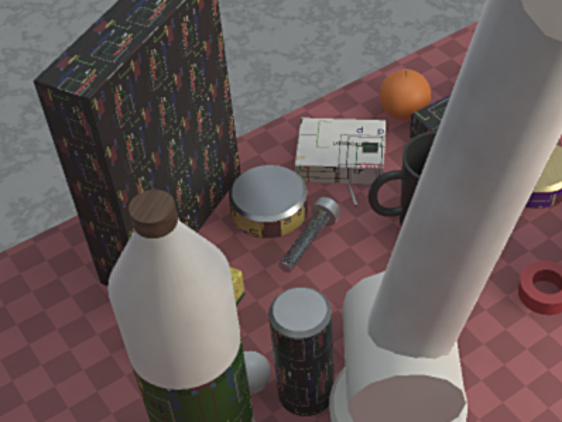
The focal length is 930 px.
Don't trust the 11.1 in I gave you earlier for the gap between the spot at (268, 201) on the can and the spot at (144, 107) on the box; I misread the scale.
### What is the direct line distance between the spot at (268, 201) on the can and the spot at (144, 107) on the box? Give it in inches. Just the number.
8.1

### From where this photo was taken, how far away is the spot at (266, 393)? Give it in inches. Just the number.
34.5

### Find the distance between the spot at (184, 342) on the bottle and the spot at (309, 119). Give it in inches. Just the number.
19.2

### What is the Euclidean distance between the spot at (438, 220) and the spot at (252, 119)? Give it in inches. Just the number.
69.4

